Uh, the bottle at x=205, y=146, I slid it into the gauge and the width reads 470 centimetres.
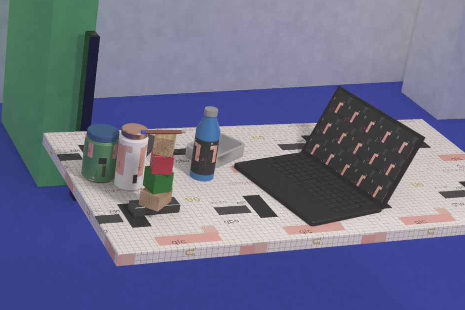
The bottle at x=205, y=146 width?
470 centimetres can't be right. It looks like about 5 centimetres.

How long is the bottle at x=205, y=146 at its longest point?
about 17 centimetres

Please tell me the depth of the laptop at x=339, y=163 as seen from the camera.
about 268 centimetres

